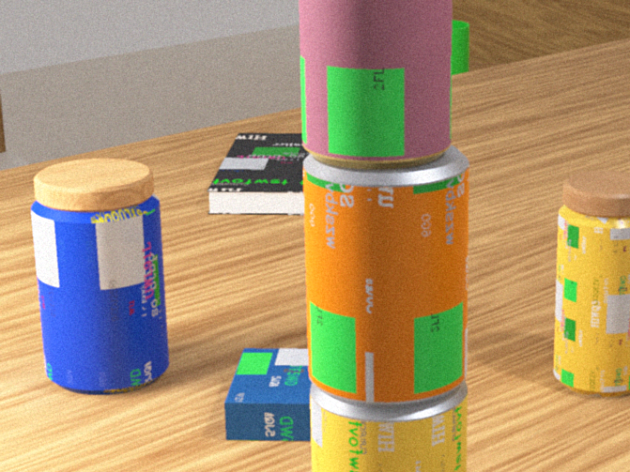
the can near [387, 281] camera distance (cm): 70
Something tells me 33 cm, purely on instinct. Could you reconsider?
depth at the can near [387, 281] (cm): 70
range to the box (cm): 95
